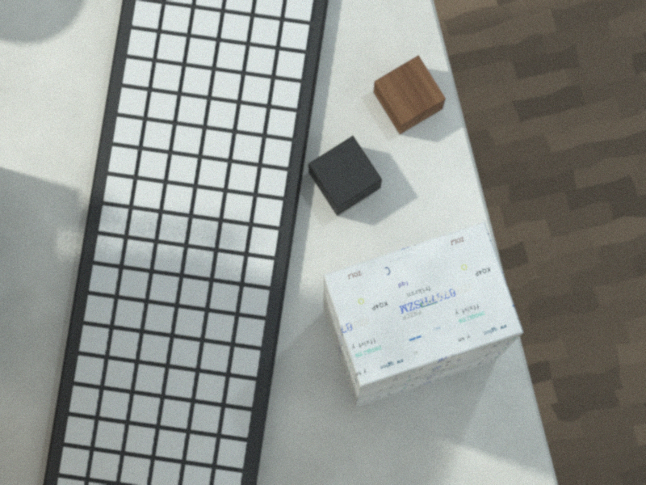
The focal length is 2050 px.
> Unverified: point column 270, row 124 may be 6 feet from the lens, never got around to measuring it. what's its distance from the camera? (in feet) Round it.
4
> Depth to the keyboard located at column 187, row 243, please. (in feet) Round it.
4
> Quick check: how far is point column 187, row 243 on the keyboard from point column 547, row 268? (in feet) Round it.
3
